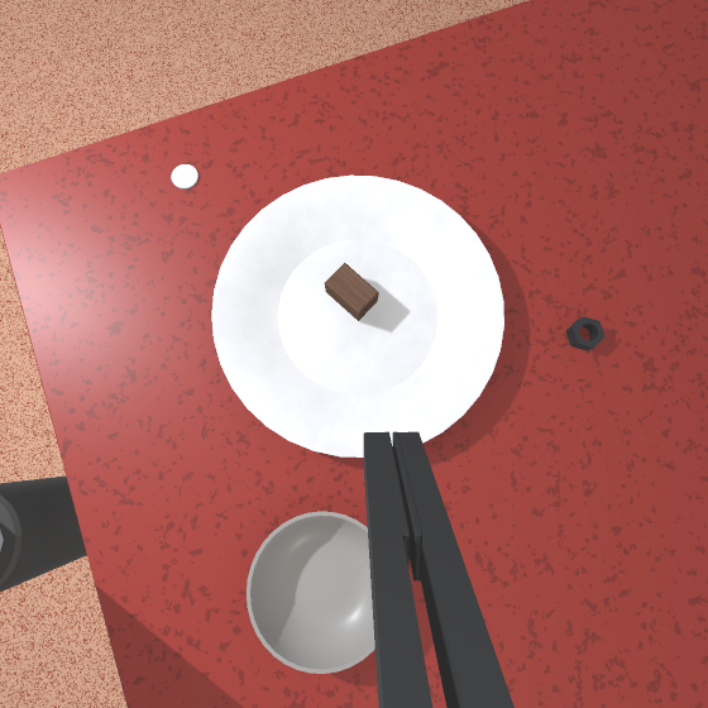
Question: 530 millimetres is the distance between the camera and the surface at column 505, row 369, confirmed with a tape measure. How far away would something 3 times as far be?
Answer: That comes to 1590 millimetres.

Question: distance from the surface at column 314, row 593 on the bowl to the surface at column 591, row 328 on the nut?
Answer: 422 millimetres

